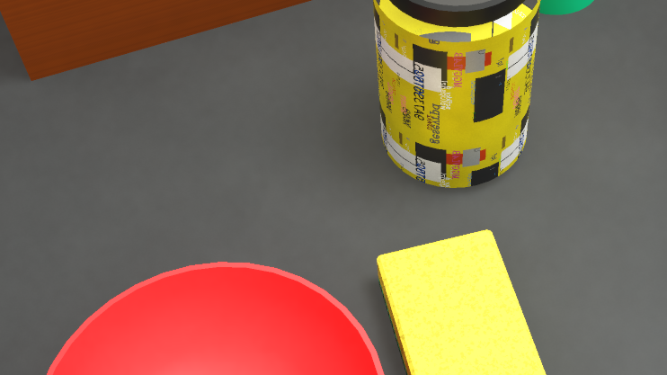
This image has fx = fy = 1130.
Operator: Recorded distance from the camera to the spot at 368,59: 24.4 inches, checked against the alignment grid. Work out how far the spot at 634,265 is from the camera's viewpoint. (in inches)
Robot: The depth is 20.9 inches.
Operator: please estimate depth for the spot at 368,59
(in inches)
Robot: Based on your figure, 24.4 inches.
